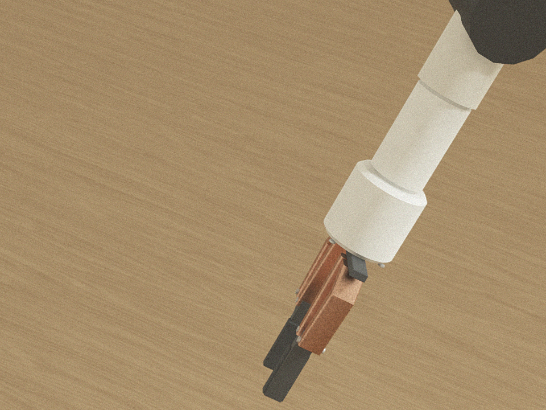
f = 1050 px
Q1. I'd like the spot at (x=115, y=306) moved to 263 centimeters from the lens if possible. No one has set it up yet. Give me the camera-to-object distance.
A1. 278.8 centimeters

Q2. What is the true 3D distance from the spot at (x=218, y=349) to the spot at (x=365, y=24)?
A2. 225.3 centimeters

